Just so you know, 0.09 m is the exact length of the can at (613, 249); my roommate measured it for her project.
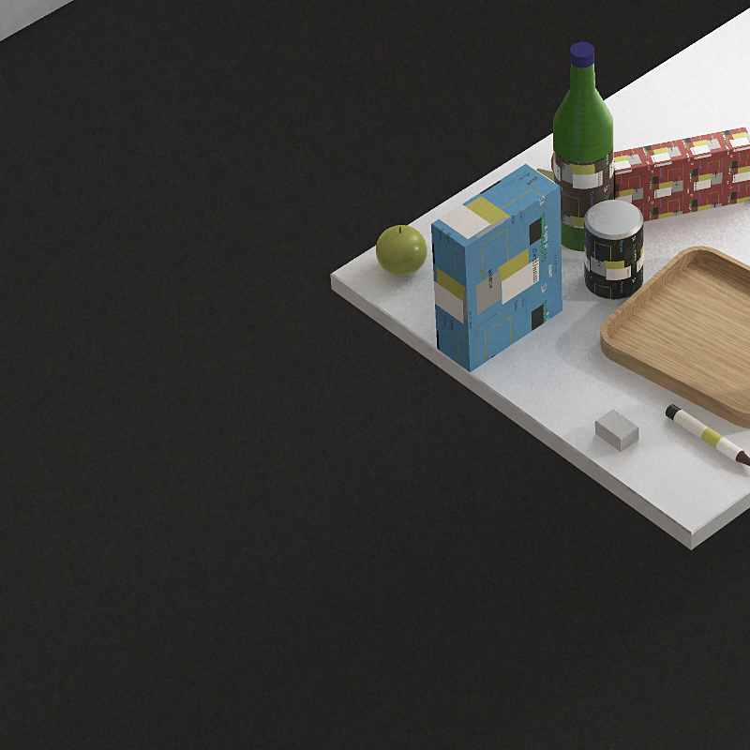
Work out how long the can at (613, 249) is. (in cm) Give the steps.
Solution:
True size = 9.0 cm, as given
No estimate is needed, so the answer is 9.0 cm.
